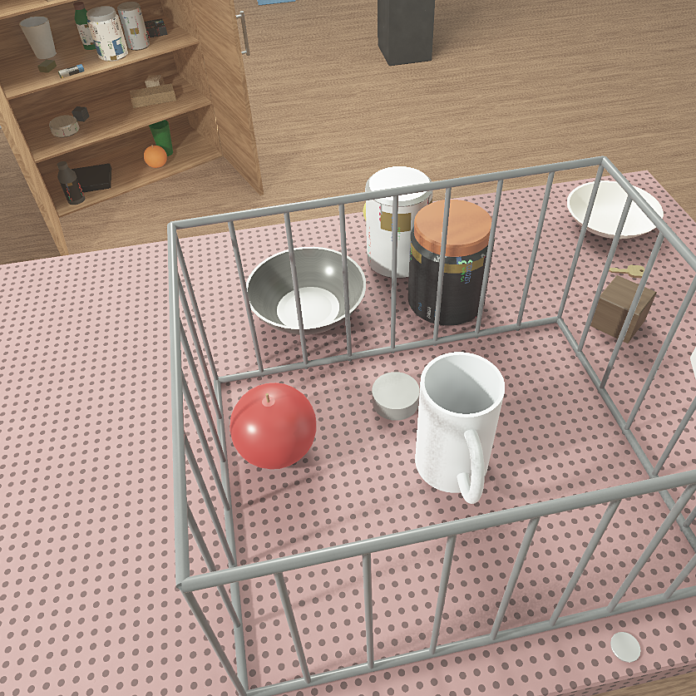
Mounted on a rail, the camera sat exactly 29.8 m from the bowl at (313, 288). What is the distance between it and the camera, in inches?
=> That 29.8 m doesn't fit this picture. I'd estimate 29.8 inches.
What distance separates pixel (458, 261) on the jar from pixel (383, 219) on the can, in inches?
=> approximately 4.3 inches
